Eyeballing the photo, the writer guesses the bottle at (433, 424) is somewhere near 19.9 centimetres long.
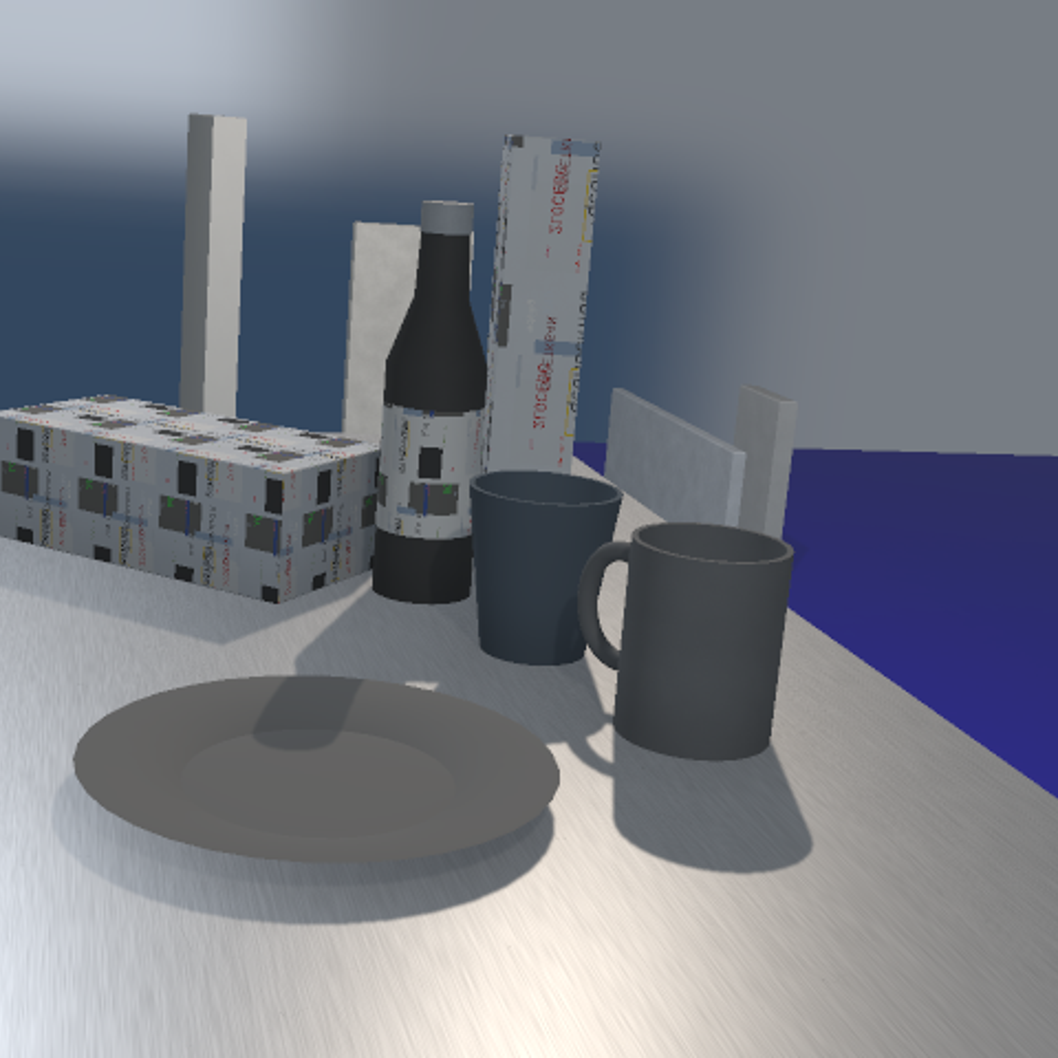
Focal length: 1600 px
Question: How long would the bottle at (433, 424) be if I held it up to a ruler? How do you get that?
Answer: Distance: about 92.0 cm
Opposite edges: (420, 603), (447, 201)
Apparent span = sqrt((447 - 420)^2 + (603 - 201)^2) = 403 px
Real span = distance * apparent span / focal length = 92.0 * 403 / 1600 = 23.2 cm
